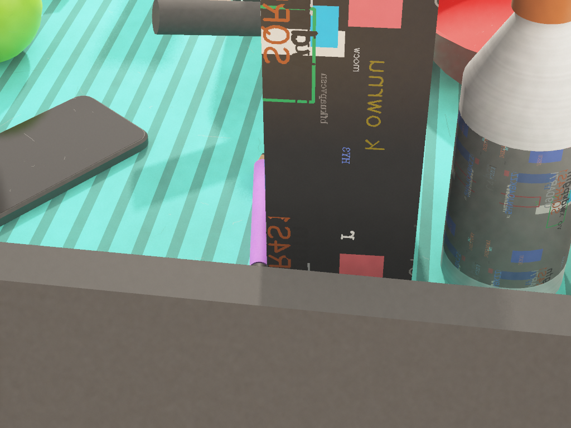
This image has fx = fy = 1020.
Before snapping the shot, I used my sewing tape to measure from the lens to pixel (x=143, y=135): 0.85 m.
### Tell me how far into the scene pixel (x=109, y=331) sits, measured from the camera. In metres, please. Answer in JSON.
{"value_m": 0.506}

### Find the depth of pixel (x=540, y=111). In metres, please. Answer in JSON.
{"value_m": 0.604}

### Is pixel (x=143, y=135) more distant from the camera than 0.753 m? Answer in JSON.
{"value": true}

